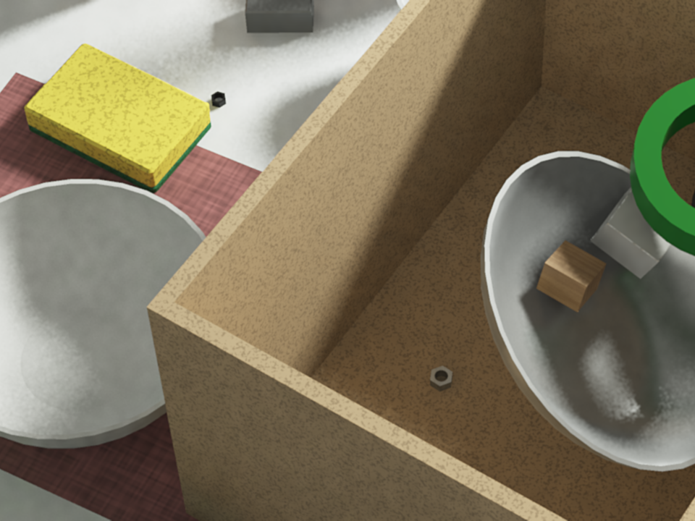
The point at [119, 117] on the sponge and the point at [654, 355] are 40.2 centimetres apart.
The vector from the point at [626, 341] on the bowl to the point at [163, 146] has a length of 34.9 centimetres.
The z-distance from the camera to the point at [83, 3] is 157.6 centimetres.
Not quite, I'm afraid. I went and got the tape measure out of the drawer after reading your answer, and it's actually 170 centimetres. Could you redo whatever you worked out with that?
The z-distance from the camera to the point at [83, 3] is 170 centimetres.
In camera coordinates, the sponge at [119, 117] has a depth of 160.1 centimetres.
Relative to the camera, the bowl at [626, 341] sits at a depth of 140.2 centimetres.
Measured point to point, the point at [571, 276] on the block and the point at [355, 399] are 20.5 centimetres apart.
